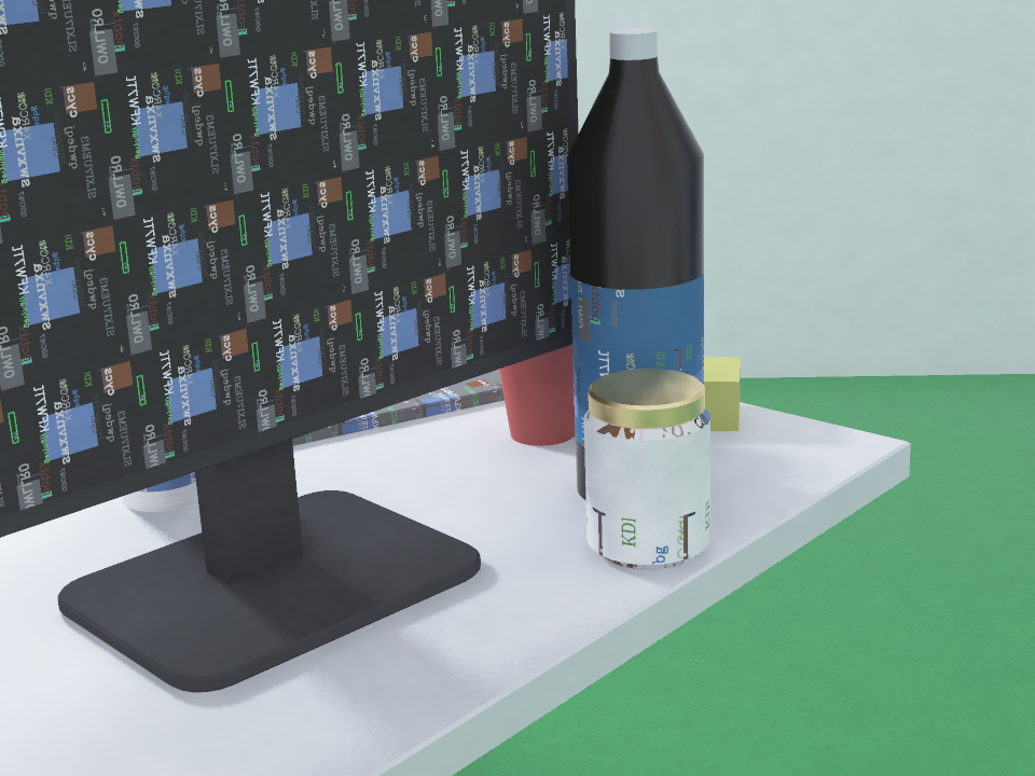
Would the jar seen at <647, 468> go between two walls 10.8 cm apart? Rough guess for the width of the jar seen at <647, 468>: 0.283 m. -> Yes.
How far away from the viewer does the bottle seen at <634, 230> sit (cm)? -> About 98.6 cm.
